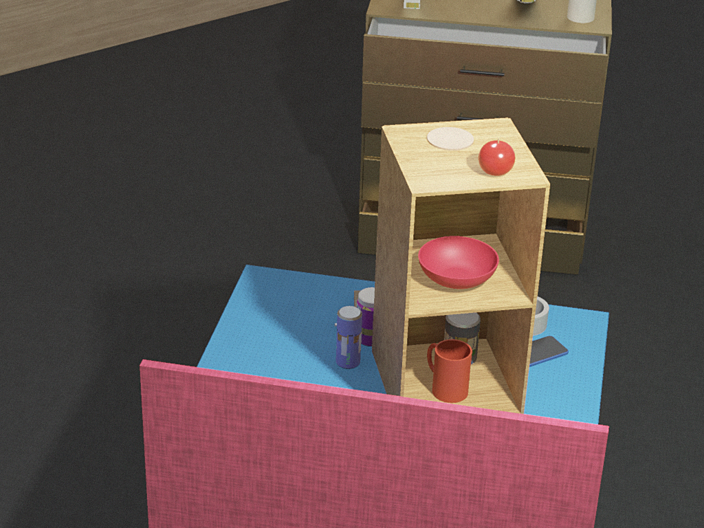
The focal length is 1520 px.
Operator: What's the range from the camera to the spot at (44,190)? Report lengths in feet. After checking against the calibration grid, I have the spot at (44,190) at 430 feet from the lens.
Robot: It looks closer to 18.2 feet, so I'd double-check that 430 feet.
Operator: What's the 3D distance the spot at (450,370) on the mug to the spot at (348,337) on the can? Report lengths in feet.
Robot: Looks like 0.8 feet.
